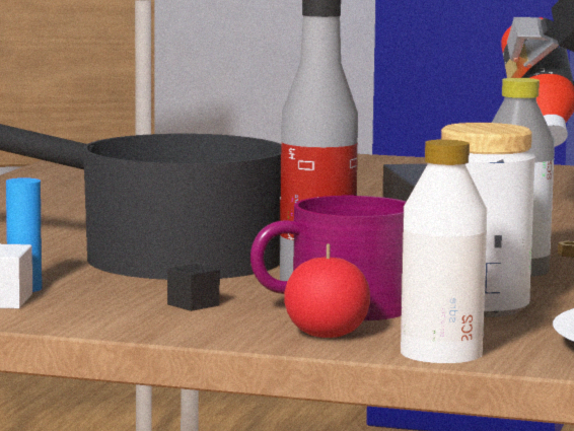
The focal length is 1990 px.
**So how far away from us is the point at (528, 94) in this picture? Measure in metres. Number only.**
1.61

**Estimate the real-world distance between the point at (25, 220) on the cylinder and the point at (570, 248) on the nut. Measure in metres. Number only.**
0.48

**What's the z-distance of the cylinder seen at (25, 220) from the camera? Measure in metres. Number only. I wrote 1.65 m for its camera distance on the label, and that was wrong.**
1.53

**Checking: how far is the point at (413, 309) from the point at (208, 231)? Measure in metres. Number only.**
0.29

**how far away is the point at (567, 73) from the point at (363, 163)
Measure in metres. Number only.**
0.42

